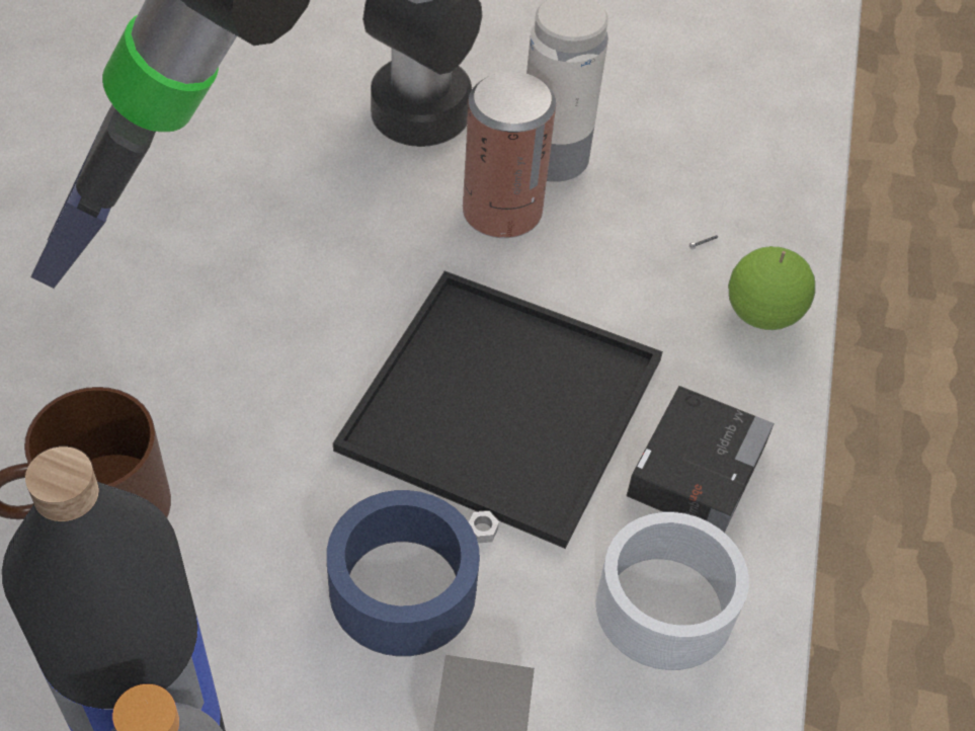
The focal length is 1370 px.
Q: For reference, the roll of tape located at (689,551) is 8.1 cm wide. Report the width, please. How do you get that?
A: Actual size ≈ 8.1 cm, as given
No estimate is needed, so the answer is 8.1 cm.
